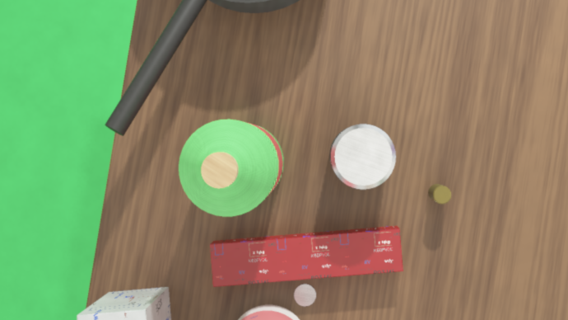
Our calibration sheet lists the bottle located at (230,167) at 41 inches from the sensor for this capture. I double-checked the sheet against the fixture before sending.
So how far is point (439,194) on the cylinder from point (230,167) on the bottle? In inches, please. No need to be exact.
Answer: 15 inches
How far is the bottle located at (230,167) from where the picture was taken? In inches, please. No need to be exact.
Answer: 41 inches
